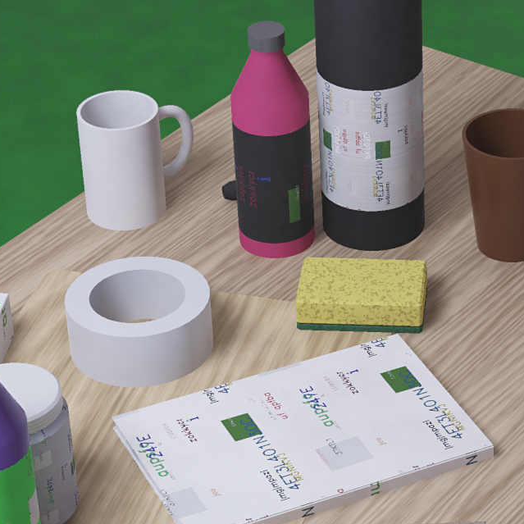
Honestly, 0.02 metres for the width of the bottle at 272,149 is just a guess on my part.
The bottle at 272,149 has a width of 0.06 metres.
